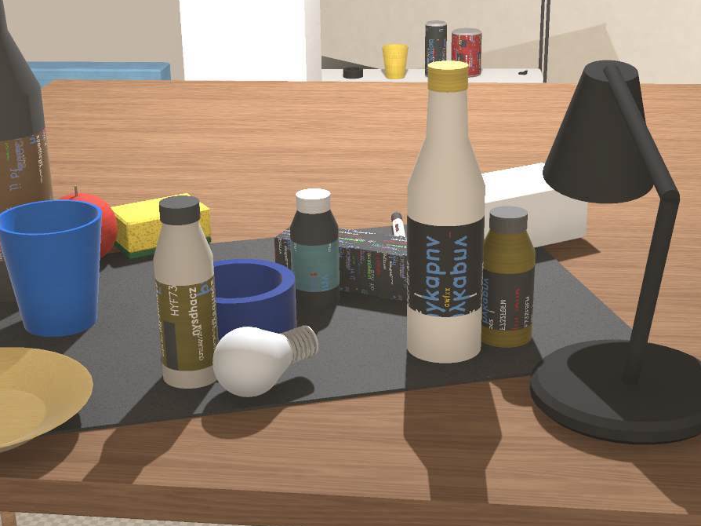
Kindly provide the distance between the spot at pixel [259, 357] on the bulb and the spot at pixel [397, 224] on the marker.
Roughly 37.8 cm.
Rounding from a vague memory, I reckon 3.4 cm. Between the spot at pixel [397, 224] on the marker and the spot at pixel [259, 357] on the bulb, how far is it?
Roughly 37.8 cm in a straight line.
